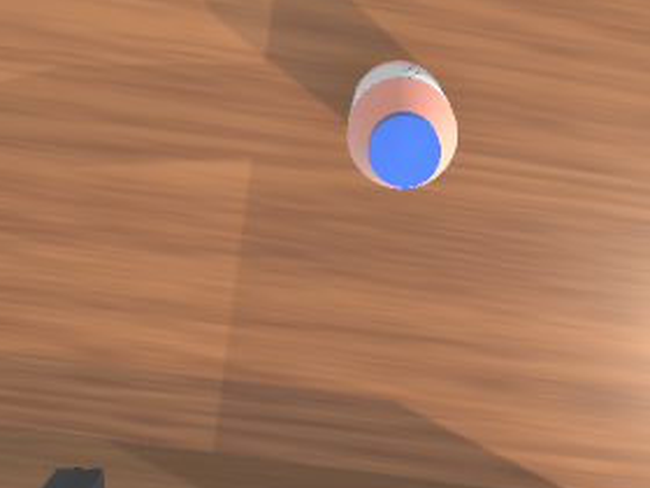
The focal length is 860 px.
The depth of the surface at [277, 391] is 52.7 centimeters.
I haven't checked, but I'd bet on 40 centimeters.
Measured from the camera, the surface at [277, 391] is 52.7 centimeters away.
